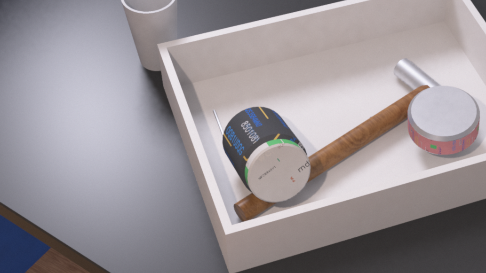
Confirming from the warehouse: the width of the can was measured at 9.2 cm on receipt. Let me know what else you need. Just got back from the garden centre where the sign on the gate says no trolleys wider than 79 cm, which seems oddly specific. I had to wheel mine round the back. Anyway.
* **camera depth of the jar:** 118.9 cm
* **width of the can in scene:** 9.2 cm
